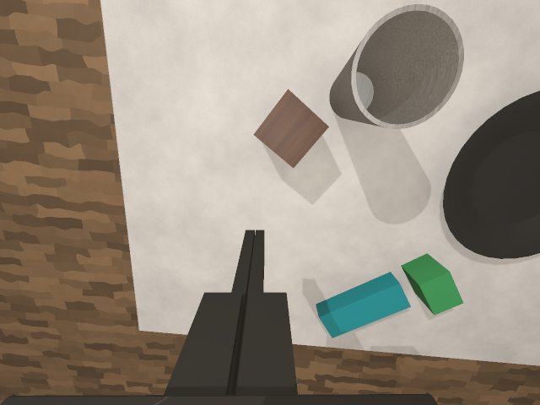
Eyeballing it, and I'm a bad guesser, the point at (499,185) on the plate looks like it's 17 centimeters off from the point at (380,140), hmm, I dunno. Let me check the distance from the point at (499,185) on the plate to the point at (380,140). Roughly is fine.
About 15 centimeters.
